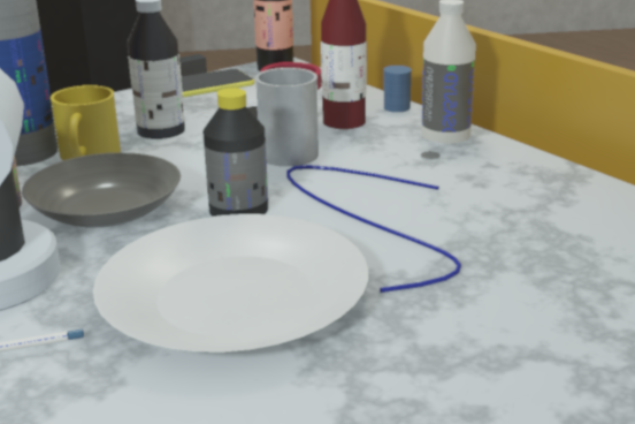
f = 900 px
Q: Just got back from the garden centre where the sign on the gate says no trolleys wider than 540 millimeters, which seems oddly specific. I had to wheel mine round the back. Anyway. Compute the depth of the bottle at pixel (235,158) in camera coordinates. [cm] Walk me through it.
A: Real size ≈ 6.2 cm
Endpoints: (205, 153), (264, 150)
Size in pixels = sqrt((264 - 205)^2 + (153 - 150)^2) = 59 px
Distance from the camera = focal length * real size / size in pixels = 900 * 6.2 / 59 = 94.6 cm
